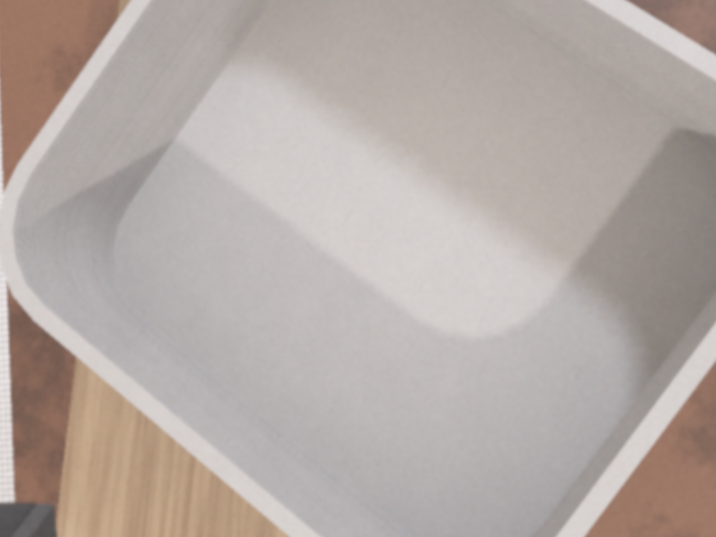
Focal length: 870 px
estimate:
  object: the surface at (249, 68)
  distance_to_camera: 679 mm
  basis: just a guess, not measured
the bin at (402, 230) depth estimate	423 mm
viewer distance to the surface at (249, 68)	452 mm
